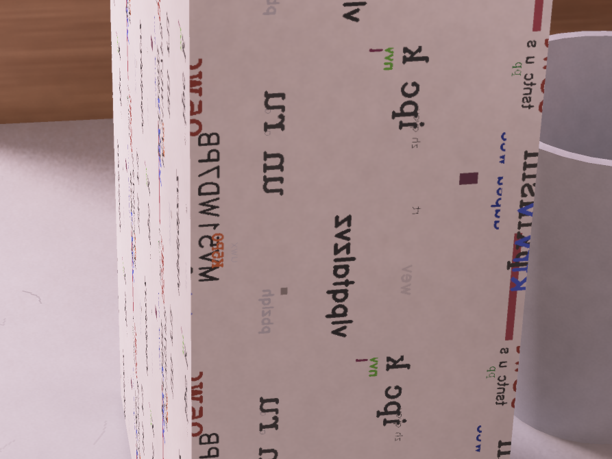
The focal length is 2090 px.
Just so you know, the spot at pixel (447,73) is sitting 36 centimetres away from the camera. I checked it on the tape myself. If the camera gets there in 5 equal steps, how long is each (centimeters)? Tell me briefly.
It works out to 7.2 cm.
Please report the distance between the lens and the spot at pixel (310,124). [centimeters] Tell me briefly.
The range from the camera to the spot at pixel (310,124) is 36.1 cm.
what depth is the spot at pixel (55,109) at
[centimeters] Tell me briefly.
Seen from the camera, the spot at pixel (55,109) lies at a depth of 71.2 cm.
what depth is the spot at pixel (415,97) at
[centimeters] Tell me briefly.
Measured from the camera, the spot at pixel (415,97) is 36.1 cm away.
